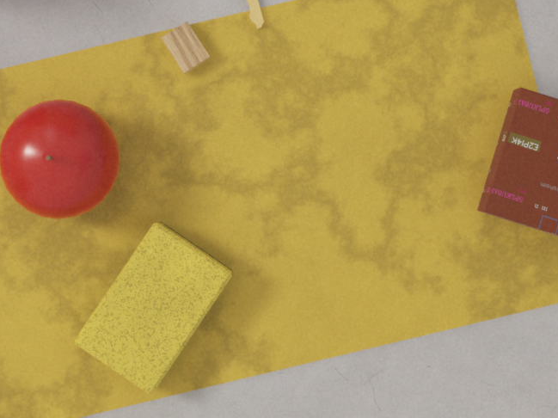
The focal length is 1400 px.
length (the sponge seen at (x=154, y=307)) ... 3.5in
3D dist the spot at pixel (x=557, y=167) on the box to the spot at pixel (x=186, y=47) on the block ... 9.4in
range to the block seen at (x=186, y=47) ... 34.4in
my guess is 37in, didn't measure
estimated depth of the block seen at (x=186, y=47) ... 34.4in
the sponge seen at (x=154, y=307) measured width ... 2.2in
